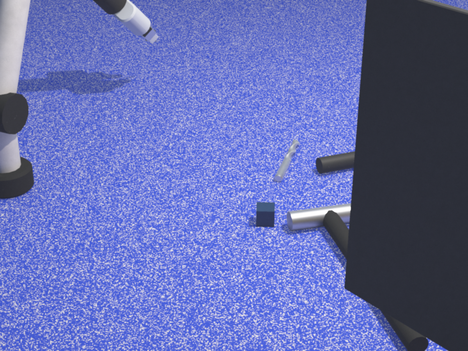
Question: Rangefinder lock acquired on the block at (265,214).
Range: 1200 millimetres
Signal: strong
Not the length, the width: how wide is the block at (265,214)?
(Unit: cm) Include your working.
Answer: Depth = 120.0 cm (from the question)
Edge pixels: (256, 214), (274, 214)
Span in pixels = 274 - 256 = 18 px
Focal length ~ 880 px
Actual span = depth * span in pixels / focal length = 120.0 * 18 / 880 = 2.5 cm
